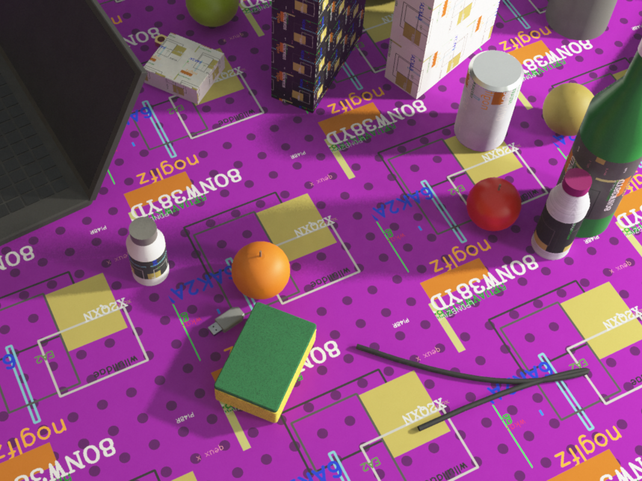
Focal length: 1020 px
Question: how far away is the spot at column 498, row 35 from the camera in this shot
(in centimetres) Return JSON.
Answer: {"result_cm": 140.6}

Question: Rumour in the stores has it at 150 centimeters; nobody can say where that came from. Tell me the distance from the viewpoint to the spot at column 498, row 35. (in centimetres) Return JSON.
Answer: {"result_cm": 140.6}

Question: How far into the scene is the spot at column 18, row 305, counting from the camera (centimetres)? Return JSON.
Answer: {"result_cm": 114.9}

